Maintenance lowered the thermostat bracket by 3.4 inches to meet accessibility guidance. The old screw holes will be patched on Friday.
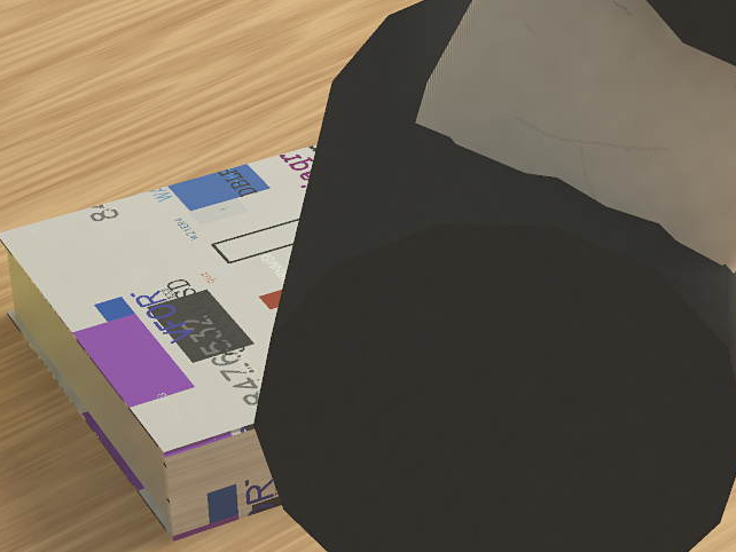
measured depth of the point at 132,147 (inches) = 32.6
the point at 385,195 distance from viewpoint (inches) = 15.7
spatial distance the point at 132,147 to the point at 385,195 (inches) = 17.2
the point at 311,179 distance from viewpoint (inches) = 17.1
